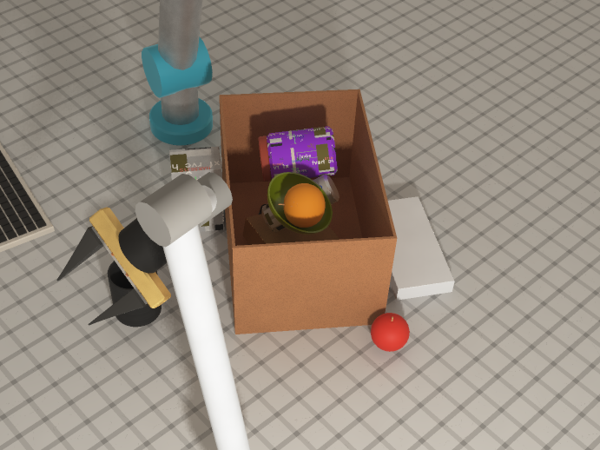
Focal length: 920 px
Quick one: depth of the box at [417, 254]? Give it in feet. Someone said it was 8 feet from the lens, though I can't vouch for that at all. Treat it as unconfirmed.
6

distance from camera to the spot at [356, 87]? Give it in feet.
7

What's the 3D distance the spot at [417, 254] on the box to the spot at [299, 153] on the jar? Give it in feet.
1

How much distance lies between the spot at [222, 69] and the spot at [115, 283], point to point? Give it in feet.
2

